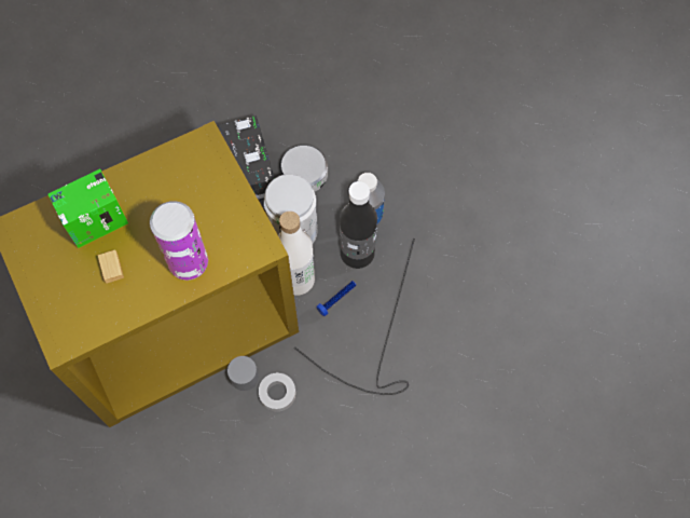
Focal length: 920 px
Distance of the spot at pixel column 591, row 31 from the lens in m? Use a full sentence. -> The distance from the camera to the spot at pixel column 591, row 31 is 1.78 m.
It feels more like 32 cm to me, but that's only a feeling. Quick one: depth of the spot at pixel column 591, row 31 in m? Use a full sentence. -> The depth of the spot at pixel column 591, row 31 is 1.78 m.
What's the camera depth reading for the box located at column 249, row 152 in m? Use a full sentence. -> The distance from the camera to the box located at column 249, row 152 is 1.6 m.
